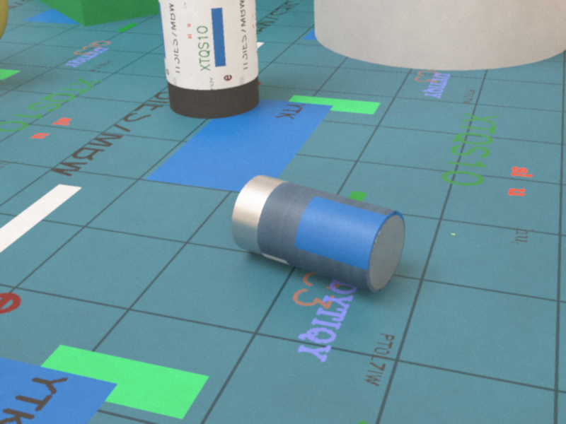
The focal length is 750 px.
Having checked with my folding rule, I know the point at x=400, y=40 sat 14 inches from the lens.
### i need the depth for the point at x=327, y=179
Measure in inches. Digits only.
10

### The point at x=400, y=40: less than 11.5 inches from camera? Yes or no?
No

